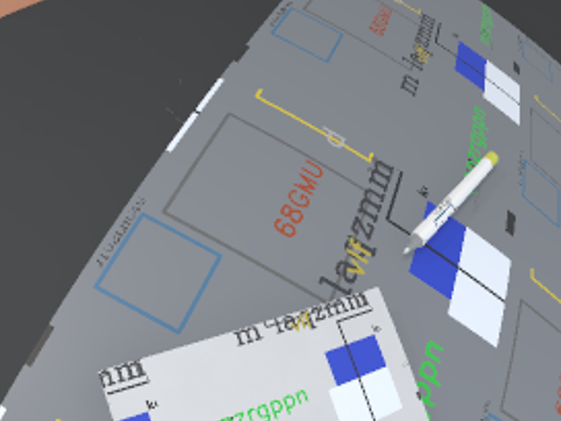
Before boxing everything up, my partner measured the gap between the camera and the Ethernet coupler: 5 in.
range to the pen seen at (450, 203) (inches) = 11.1
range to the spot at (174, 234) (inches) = 8.6
